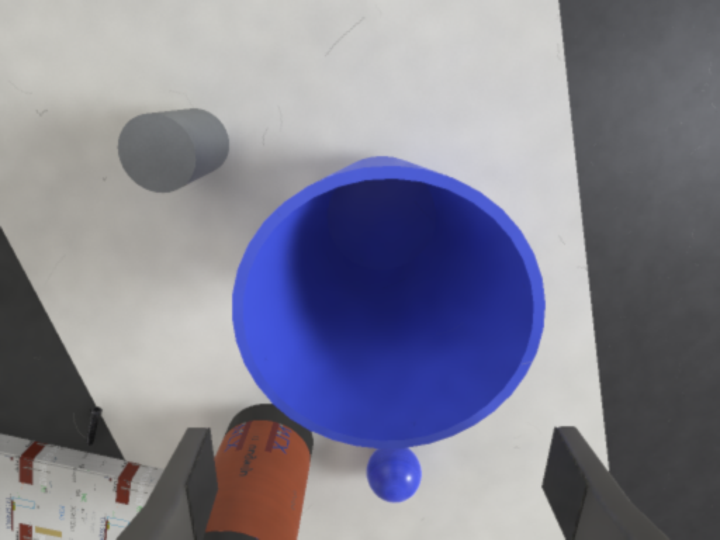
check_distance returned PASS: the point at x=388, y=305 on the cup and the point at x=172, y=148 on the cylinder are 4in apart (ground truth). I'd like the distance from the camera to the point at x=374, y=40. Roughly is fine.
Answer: 8in
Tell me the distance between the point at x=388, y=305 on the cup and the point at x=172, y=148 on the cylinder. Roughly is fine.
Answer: 4in
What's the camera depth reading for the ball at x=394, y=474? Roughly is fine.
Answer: 10in
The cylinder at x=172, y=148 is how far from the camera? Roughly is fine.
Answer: 7in
